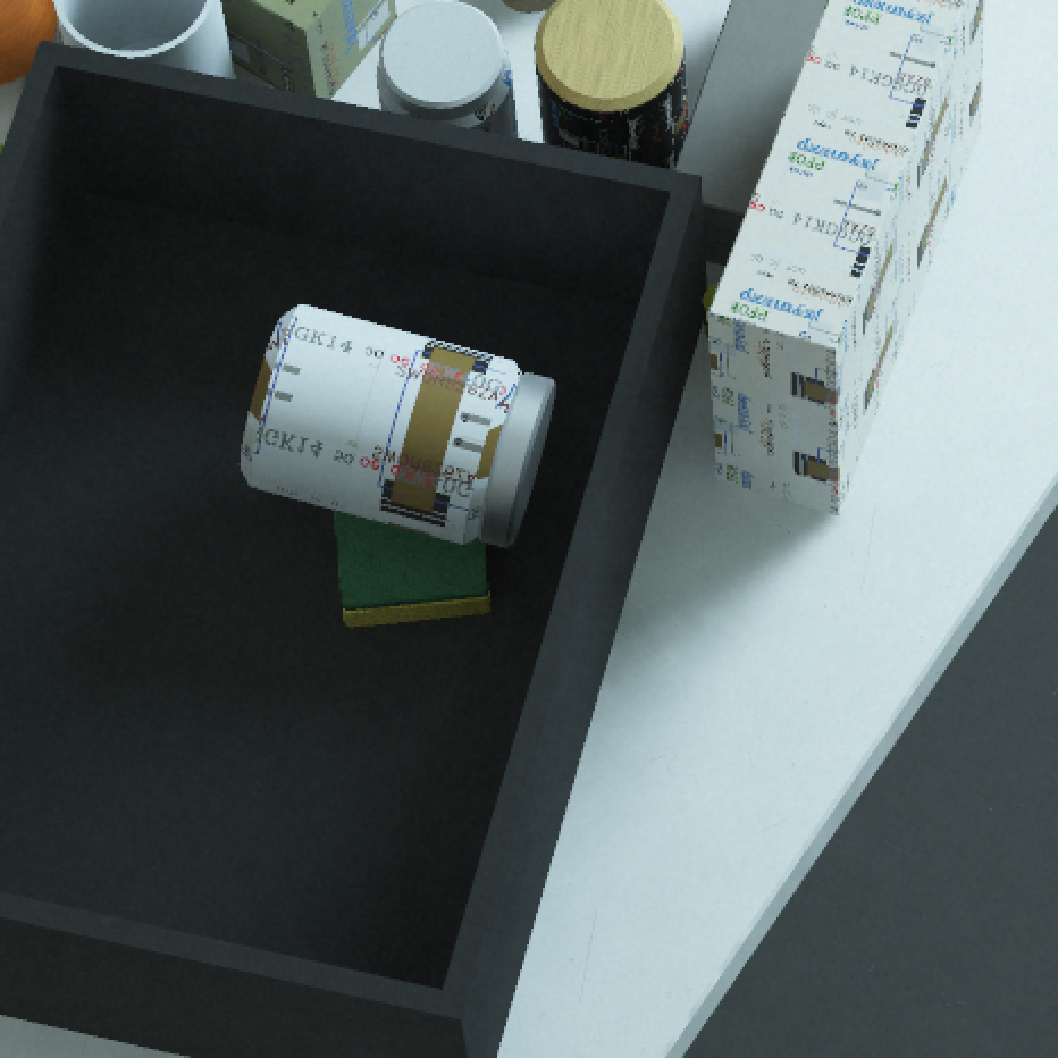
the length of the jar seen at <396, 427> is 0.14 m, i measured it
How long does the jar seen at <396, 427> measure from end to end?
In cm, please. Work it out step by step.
True span ≈ 14.0 cm (your figure)
No estimate is needed, so the answer is 14.0 cm.
